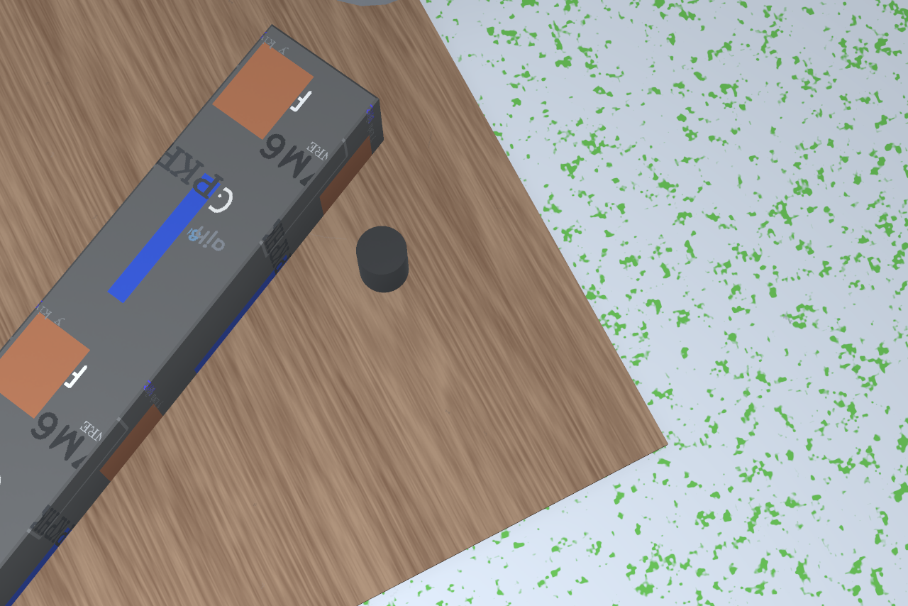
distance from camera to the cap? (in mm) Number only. 592
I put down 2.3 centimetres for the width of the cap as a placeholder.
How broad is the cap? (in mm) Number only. 16
